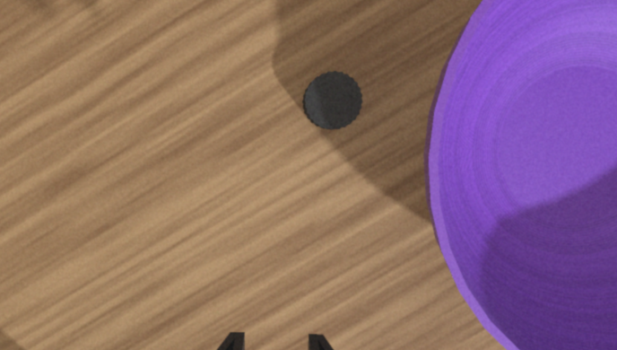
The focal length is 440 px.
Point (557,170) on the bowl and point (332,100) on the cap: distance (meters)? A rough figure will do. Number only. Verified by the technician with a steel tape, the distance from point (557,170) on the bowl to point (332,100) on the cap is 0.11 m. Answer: 0.11
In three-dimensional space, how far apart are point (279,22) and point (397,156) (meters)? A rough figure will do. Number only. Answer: 0.08
